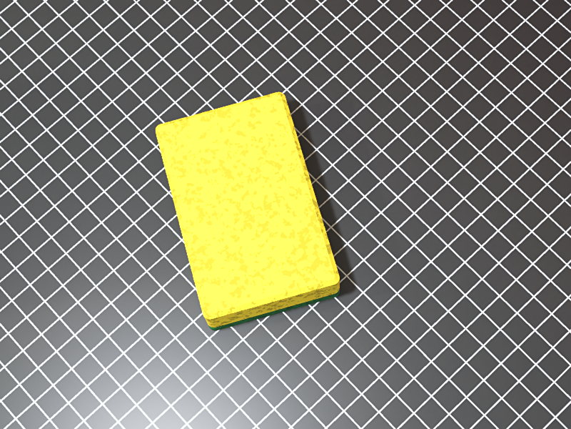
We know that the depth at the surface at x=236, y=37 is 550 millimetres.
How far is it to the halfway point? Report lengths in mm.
275
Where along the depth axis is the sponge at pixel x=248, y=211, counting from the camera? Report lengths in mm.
495
